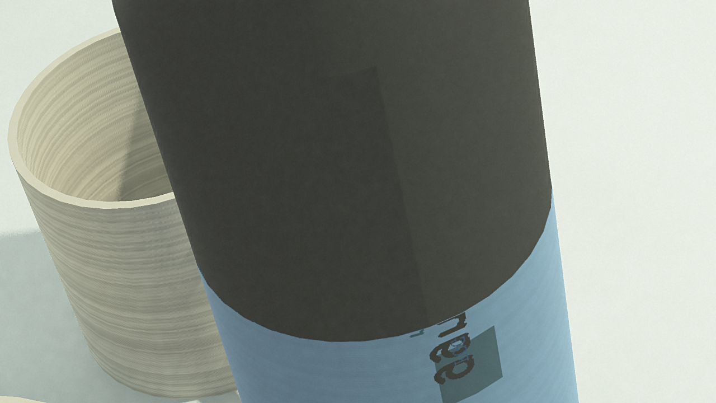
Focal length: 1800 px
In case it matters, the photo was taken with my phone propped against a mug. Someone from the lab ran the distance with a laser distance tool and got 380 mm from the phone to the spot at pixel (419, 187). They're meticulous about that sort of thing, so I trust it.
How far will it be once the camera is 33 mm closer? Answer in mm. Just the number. 347
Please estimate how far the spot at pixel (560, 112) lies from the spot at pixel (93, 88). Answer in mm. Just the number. 180
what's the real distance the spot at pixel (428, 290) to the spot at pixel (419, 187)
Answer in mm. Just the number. 31
